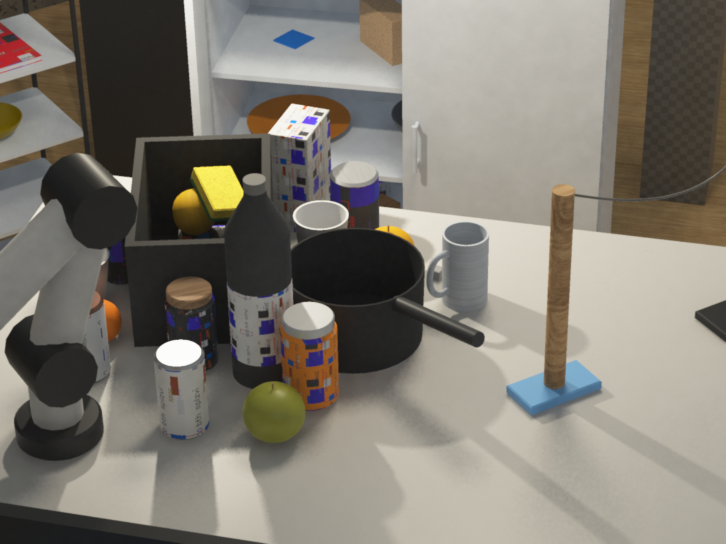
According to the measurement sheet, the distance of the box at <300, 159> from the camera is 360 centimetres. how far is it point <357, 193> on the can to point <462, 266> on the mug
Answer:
28 centimetres
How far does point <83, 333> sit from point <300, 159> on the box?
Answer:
67 centimetres
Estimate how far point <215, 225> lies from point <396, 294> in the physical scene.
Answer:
35 centimetres
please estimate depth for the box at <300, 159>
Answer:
360 centimetres
